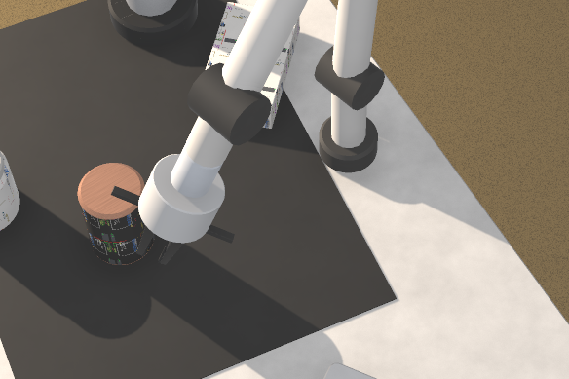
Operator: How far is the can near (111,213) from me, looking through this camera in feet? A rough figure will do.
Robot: 5
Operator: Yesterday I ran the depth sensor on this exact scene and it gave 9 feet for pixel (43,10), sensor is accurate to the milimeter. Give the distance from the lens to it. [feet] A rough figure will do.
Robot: 9
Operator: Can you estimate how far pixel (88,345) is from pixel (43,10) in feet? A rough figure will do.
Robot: 4
